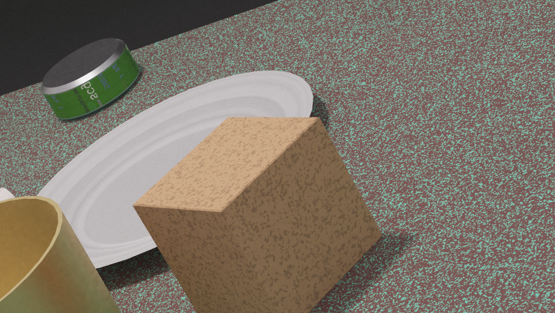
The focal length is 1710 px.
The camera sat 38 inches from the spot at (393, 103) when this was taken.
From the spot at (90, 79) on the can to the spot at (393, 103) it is 11 inches.
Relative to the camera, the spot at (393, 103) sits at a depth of 38 inches.
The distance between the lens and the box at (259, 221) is 31 inches.
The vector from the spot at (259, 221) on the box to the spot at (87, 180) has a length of 11 inches.
